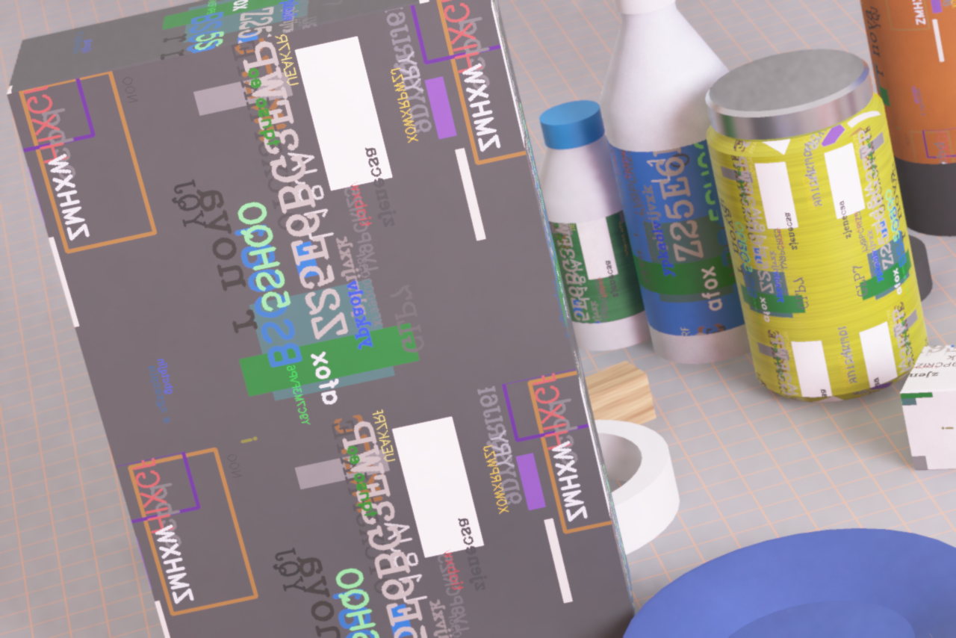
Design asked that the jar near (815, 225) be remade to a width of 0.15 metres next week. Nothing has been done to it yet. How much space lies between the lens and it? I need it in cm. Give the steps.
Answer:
Physical span ≈ 8.0 cm
Endpoints: (729, 244), (902, 208)
Span in the image = √((902 - 729)² + (244 - 208)²) = 177 px
Focal length ≈ 3600 px
Depth = focal length × physical span / span in the image = 3600 × 8.0 / 177 = 162.7 cm
